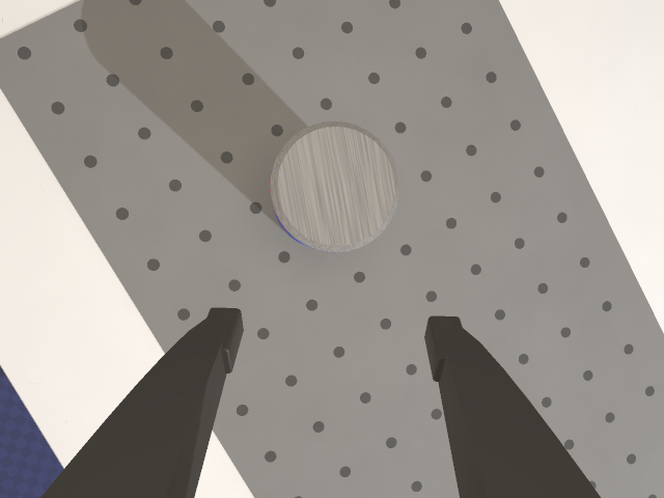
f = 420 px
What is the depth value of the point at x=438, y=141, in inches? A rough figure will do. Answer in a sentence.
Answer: The camera is 14 inches from the point at x=438, y=141.
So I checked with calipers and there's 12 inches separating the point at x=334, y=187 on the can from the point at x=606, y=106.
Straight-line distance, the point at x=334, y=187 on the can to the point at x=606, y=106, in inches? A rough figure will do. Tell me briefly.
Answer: 12 inches
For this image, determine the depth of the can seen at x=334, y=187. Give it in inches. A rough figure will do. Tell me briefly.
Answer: 10 inches from the camera.
